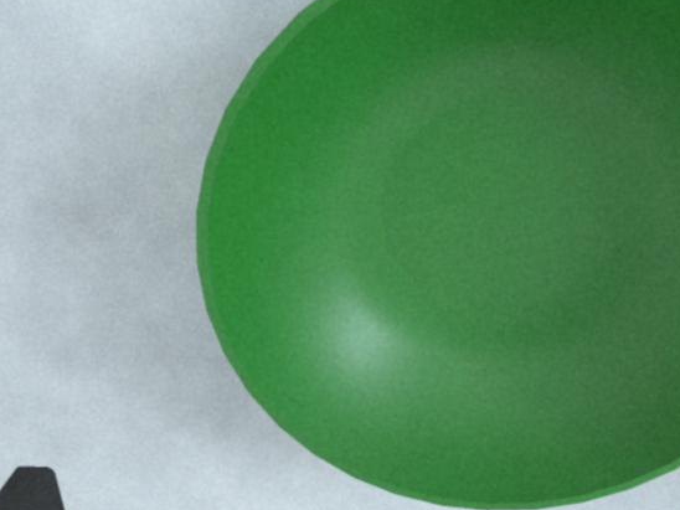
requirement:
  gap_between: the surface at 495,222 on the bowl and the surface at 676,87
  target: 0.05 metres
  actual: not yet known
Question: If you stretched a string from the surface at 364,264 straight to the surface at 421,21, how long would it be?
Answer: 0.081 metres.

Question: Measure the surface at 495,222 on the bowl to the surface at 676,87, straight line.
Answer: 0.064 metres.

